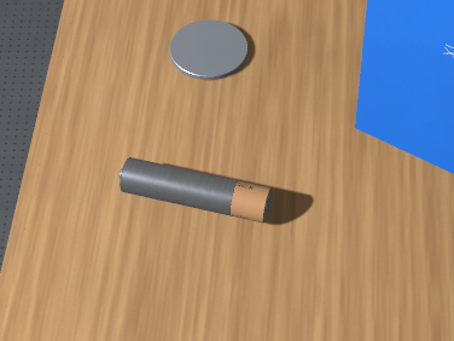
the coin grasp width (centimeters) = 2.5
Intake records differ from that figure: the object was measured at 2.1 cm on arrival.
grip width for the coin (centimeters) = 2.1
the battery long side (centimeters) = 3.8
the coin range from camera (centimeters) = 37.7
